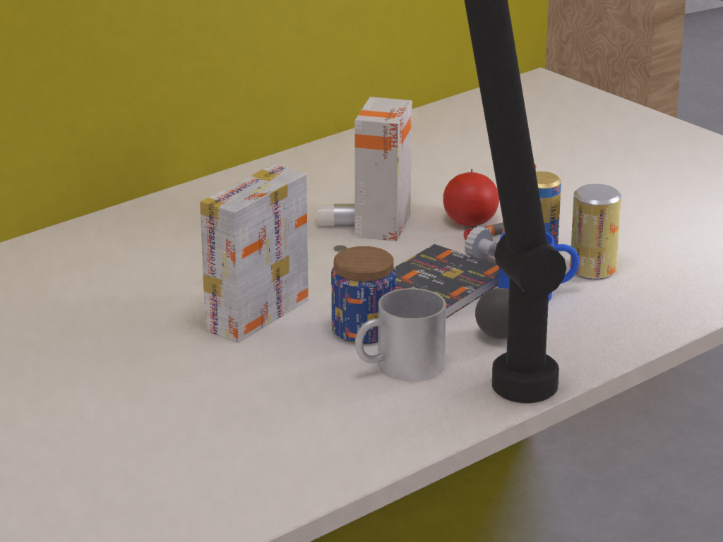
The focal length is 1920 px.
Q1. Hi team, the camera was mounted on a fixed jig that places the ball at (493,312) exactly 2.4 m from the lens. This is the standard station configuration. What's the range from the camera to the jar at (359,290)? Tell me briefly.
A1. 2.39 m.

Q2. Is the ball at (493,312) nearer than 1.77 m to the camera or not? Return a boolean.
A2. False

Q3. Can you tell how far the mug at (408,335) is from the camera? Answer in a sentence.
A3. The camera is 2.31 m from the mug at (408,335).

